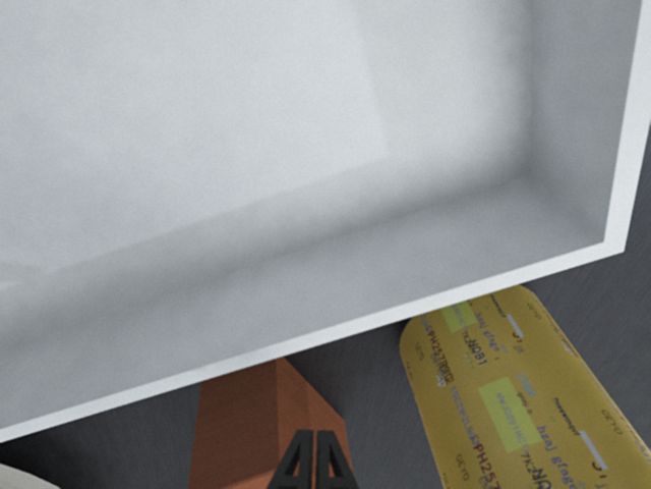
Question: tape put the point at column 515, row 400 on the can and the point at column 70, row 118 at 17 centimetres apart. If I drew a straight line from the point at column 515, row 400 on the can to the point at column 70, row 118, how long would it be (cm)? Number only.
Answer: 17

